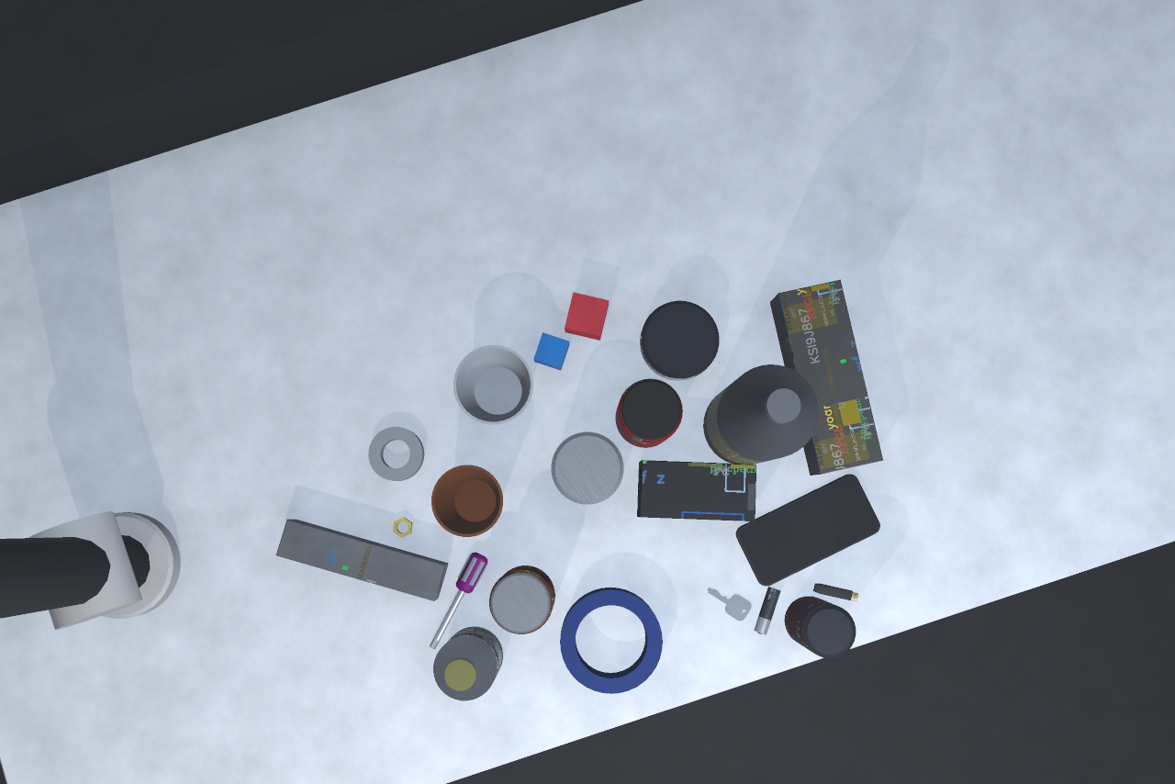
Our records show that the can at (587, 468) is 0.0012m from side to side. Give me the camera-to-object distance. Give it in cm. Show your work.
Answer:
0.0012m can't be right, so I'll go by the picture.
Physical span ≈ 7.2 cm
Edges: (552, 468), (622, 468)
Span in pixels = 622 - 552 = 70 px
Focal length ≈ 1390 px
Depth = focal length · physical span / span in pixels = 1390 · 7.2 / 70 = 143.0 cm
